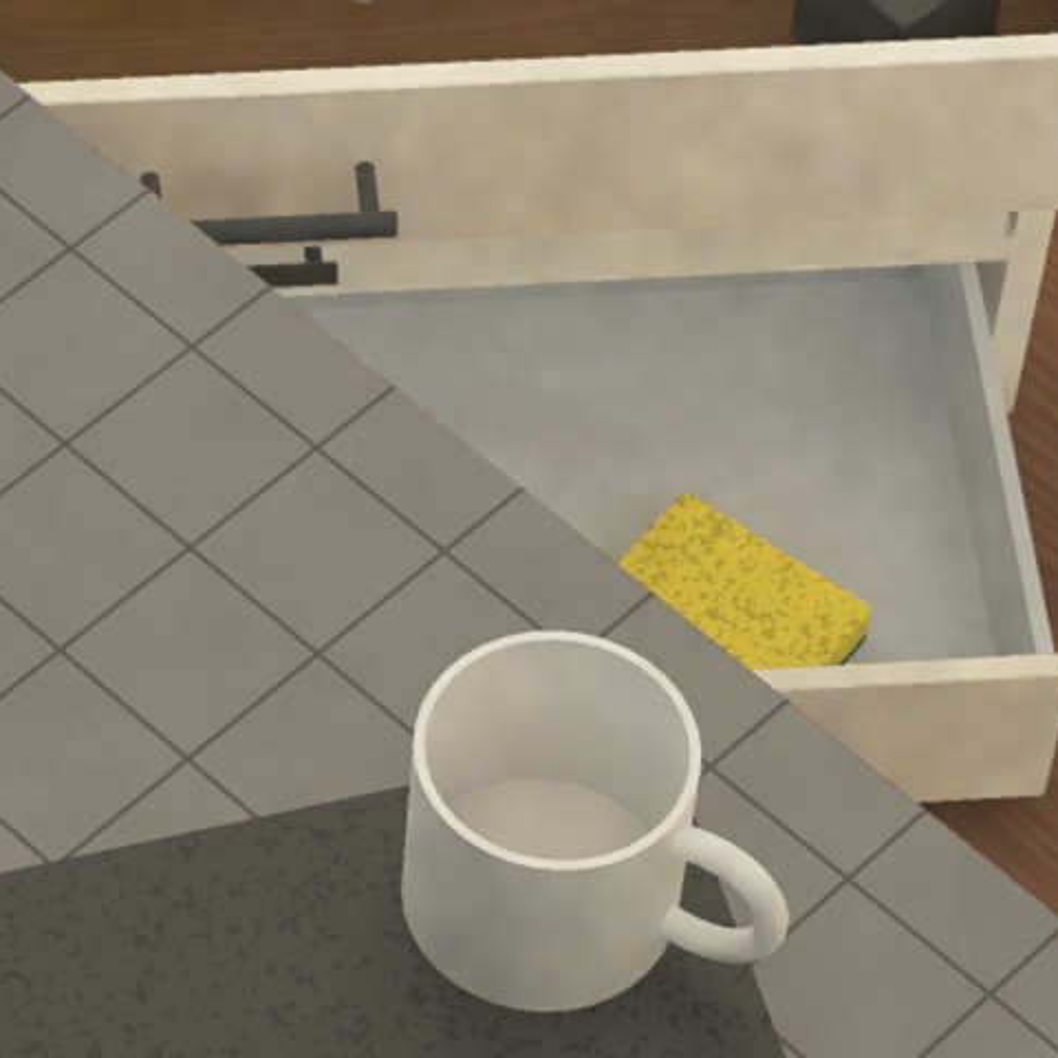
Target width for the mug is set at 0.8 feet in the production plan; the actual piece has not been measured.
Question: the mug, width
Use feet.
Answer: 0.3

